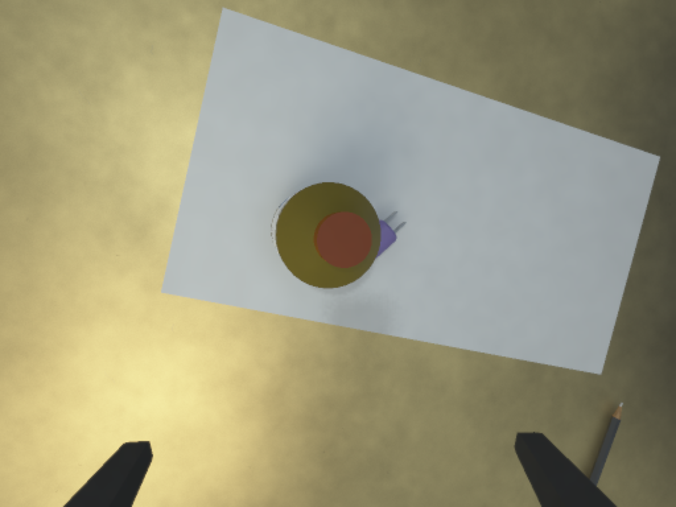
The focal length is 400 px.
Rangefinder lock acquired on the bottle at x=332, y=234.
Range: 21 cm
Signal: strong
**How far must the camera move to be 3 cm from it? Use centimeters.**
18 cm

